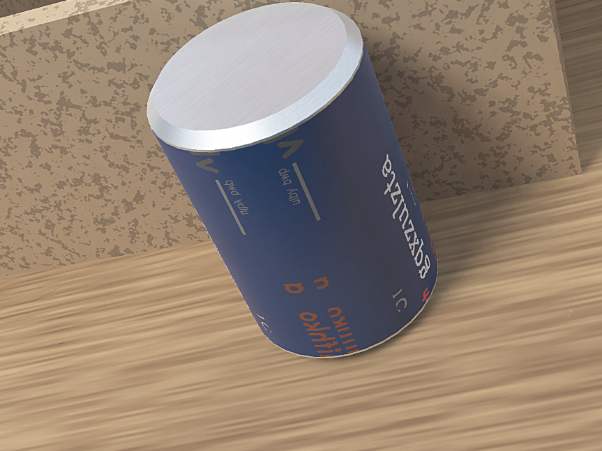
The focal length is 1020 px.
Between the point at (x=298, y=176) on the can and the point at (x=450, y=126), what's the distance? 9.9 cm
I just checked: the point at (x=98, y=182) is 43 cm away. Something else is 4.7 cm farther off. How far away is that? 47.7 cm
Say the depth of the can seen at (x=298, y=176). 31.4 cm
